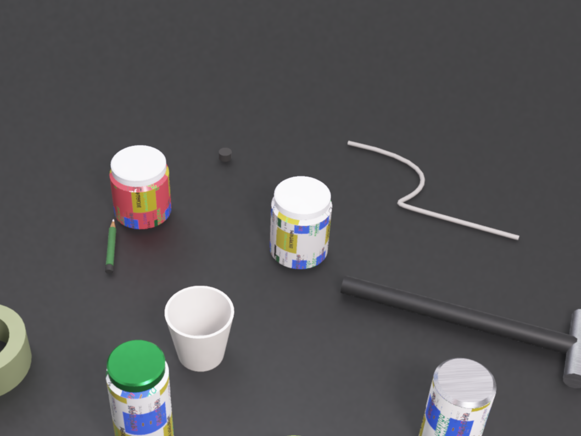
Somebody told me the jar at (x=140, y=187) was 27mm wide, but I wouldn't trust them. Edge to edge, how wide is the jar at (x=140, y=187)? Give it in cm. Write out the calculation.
Depth ≈ 127.5 cm
Edges: (111, 189), (169, 185)
Span in the image = sqrt((169 - 111)^2 + (189 - 185)^2) = 58 px
Focal length ≈ 910 px
Actual span = depth * span in the image / focal length = 127.5 * 58 / 910 = 8.1 cm
